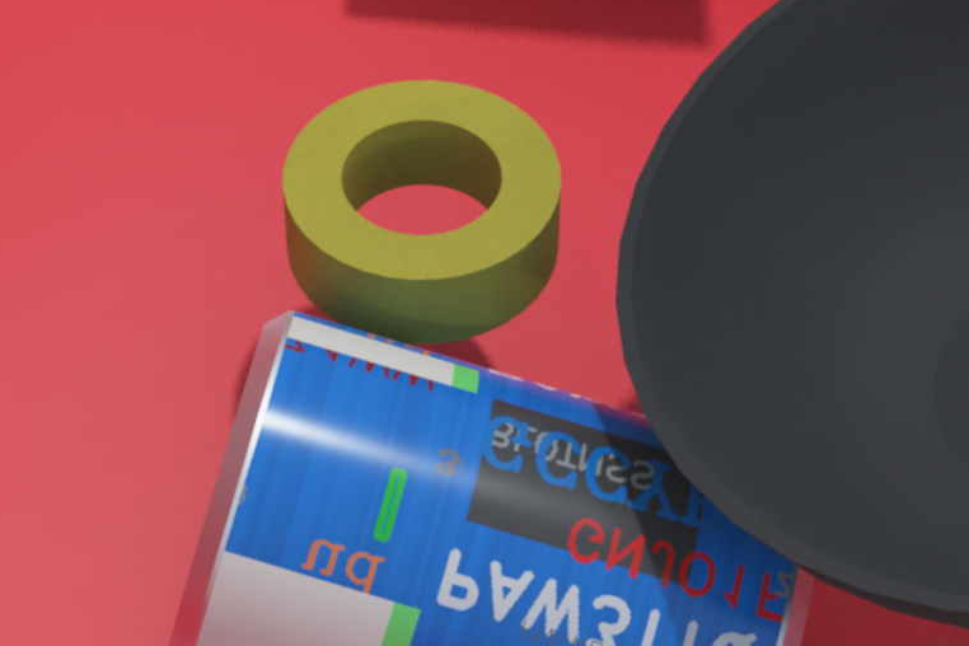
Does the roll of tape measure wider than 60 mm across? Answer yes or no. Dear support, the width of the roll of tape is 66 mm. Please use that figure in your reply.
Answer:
Yes
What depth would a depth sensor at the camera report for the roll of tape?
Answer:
That's 647 mm.
